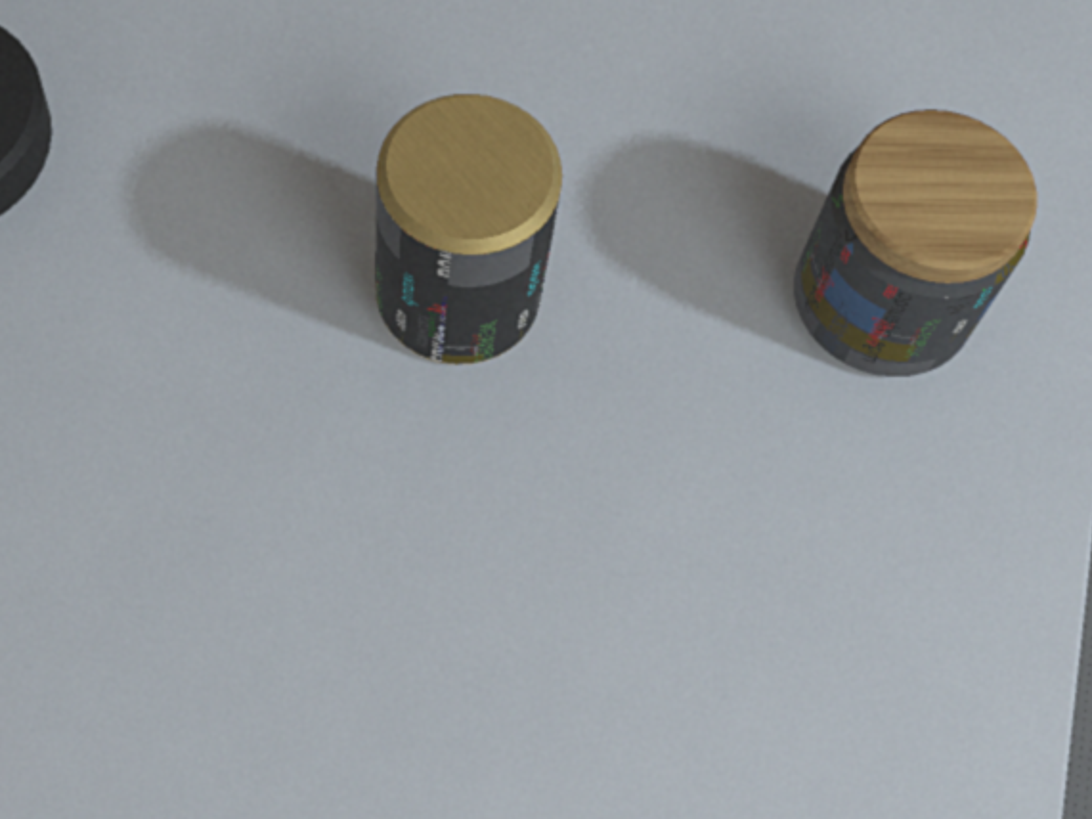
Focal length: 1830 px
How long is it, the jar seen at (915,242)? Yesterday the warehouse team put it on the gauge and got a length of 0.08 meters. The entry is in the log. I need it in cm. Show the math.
Real span ~ 8.0 cm (your figure)
Answer: 8.0 cm
